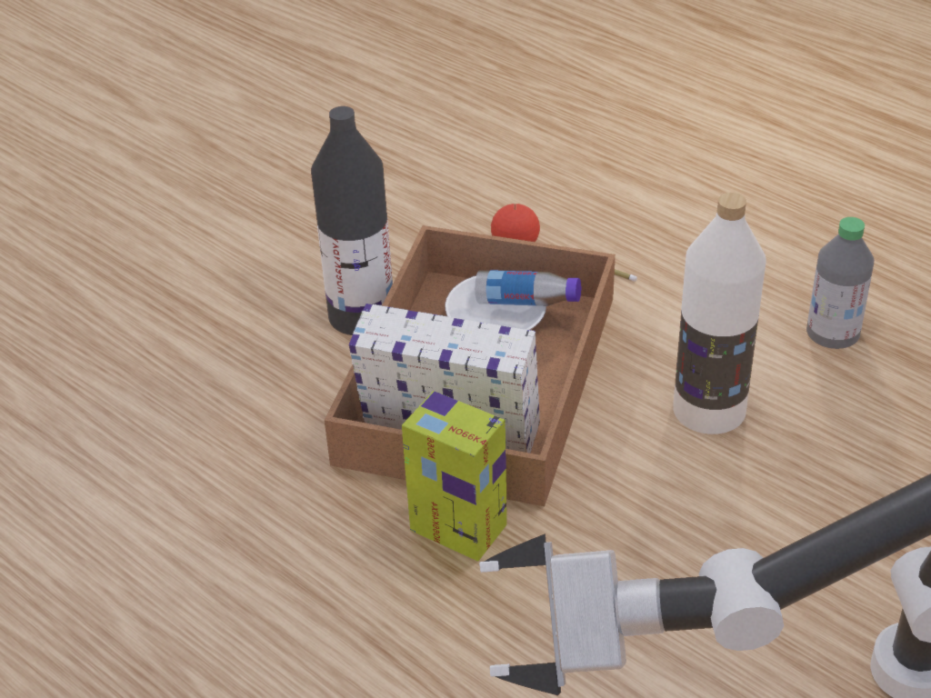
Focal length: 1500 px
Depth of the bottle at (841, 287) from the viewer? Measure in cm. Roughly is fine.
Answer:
183 centimeters
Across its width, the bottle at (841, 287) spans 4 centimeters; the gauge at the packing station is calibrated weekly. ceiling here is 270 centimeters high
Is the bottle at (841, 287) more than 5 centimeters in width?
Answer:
No
